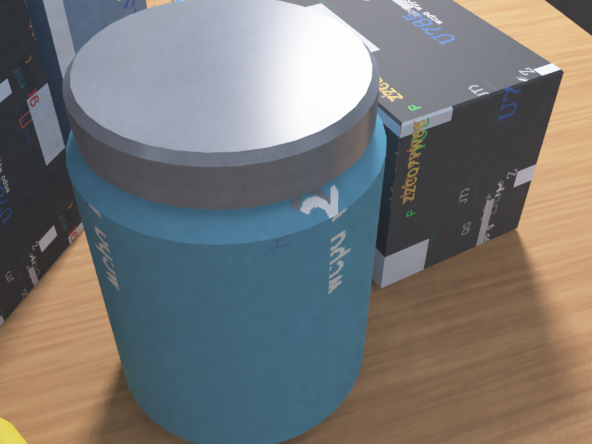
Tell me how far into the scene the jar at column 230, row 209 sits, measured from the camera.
approx. 147 millimetres
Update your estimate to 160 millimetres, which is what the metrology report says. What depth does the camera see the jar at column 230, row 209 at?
160 millimetres
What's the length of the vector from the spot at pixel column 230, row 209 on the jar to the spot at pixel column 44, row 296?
approx. 145 millimetres
